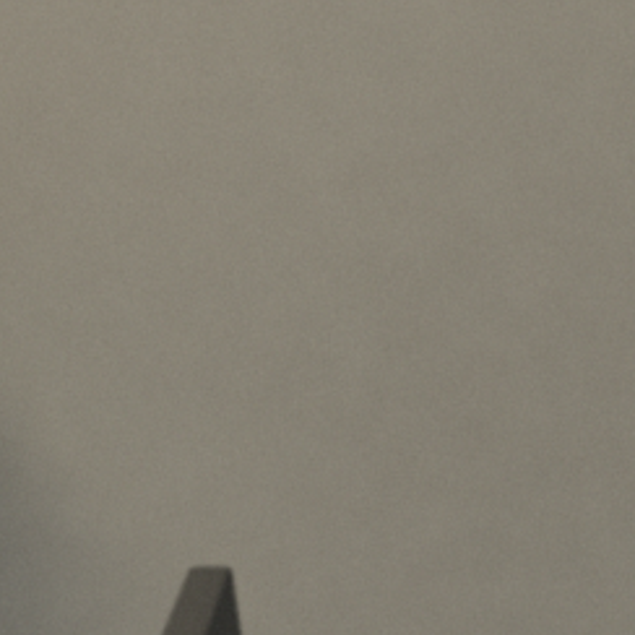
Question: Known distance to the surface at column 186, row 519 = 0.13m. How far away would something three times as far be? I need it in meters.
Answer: It works out to 0.39m.

